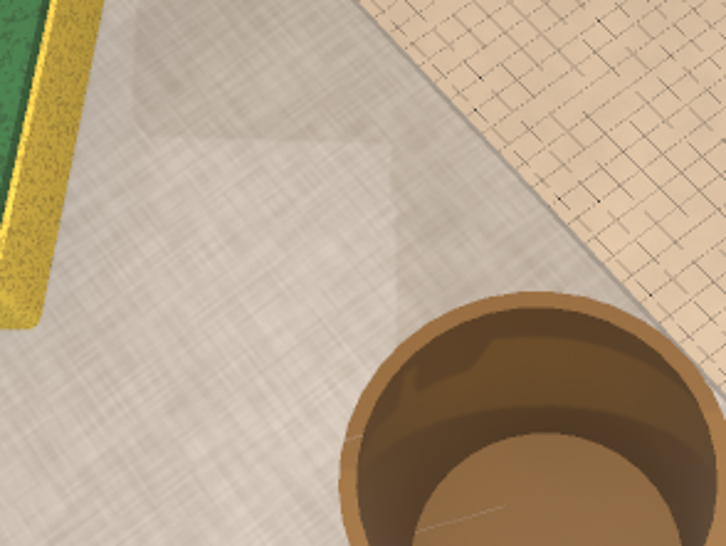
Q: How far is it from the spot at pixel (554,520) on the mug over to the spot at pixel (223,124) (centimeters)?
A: about 13.7 cm
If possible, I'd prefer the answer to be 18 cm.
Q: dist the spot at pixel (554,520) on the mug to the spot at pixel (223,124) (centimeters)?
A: about 13.7 cm
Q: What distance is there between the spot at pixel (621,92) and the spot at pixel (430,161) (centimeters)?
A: about 93 cm
